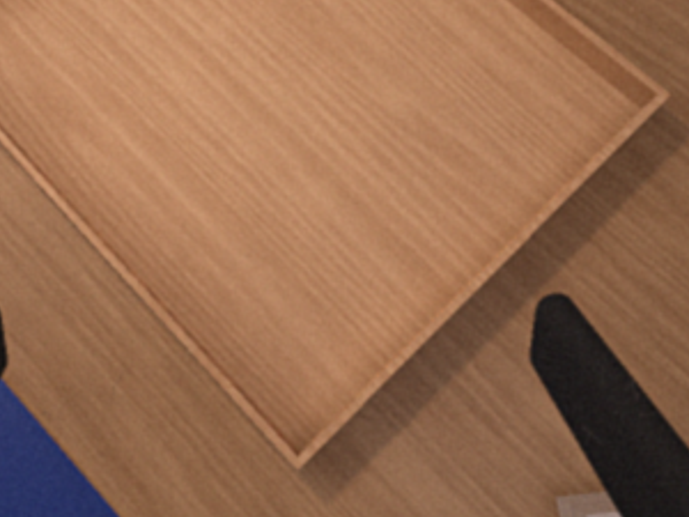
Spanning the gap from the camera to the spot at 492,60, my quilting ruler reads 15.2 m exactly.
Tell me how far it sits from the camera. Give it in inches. I think there's been a mix-up: it looks like 15.2 inches, not 15.2 m.
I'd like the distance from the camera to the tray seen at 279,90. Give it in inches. 15.1 inches
